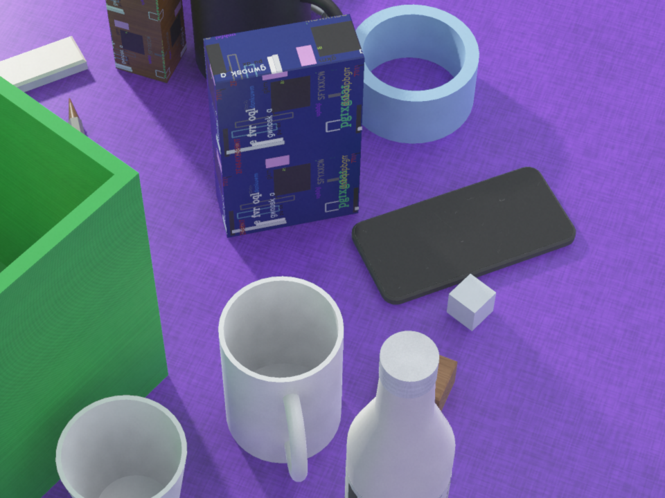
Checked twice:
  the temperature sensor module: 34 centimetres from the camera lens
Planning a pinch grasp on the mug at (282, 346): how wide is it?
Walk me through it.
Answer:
Depth ≈ 97.3 cm
Opposite edges: (223, 379), (341, 379)
Size in the image = 341 - 223 = 118 px
Focal length ≈ 1580 px
Real size = depth × size in the image / focal length = 97.3 × 118 / 1580 = 7.3 cm
